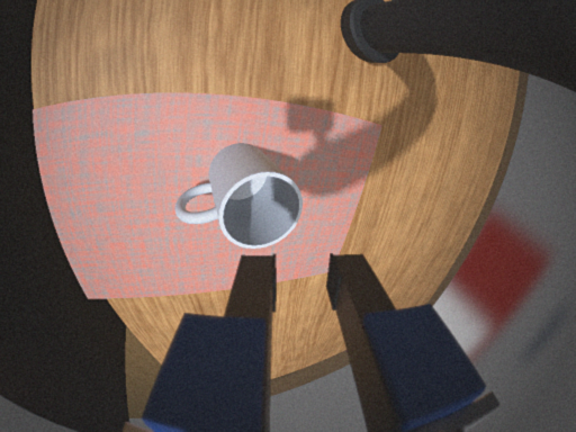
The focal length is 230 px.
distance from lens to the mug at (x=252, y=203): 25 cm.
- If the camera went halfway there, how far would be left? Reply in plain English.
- That would be 12.5 cm.
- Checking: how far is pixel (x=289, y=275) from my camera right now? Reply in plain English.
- The scene depth at pixel (x=289, y=275) is 37.3 cm.
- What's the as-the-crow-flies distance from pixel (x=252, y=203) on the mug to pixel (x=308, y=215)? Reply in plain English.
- Measured in 3D, the distance from pixel (x=252, y=203) on the mug to pixel (x=308, y=215) is 9.9 cm.
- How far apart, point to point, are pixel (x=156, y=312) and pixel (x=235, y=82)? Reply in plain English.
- The vector from pixel (x=156, y=312) to pixel (x=235, y=82) has a length of 35.1 cm.
